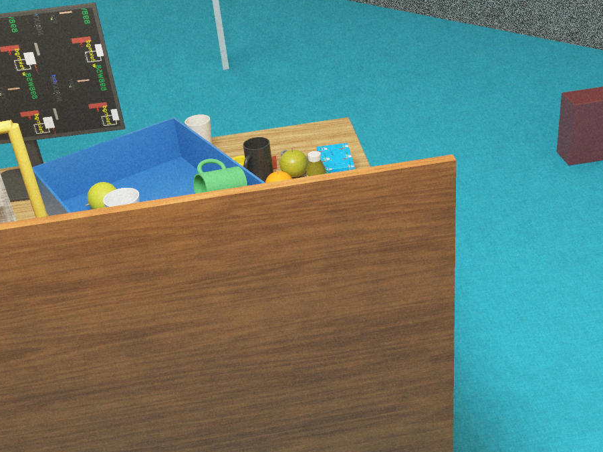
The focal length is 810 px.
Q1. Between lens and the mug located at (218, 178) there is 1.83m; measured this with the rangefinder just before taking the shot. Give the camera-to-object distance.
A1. 1.83m

